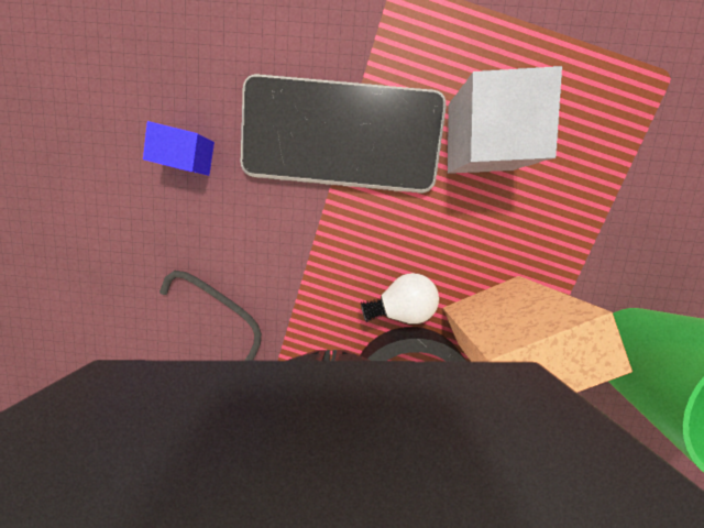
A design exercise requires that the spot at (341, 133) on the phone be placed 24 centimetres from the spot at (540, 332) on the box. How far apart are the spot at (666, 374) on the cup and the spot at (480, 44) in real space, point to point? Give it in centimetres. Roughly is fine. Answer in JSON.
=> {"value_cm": 24}
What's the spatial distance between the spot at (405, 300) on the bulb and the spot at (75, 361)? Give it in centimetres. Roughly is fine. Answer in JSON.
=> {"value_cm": 29}
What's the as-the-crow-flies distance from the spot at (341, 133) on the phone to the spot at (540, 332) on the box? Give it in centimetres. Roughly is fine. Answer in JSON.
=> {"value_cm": 18}
